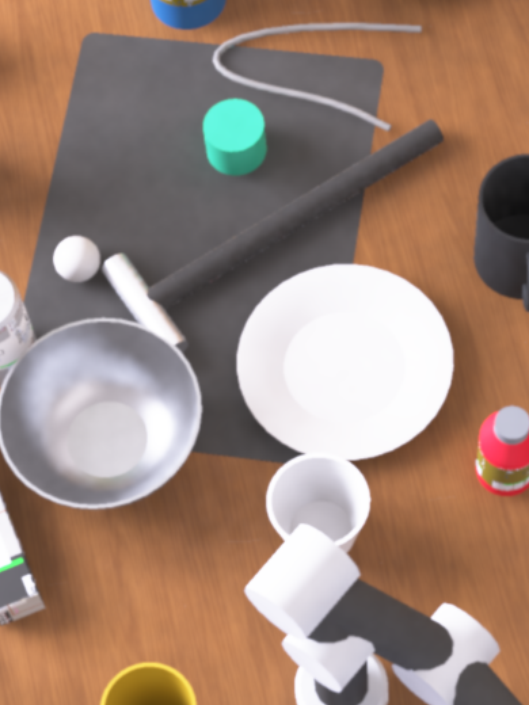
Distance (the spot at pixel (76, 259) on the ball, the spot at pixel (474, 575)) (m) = 0.47
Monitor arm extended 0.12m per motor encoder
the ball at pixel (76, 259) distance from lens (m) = 1.88
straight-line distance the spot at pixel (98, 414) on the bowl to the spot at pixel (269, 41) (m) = 0.43
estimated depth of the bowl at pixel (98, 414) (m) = 1.85
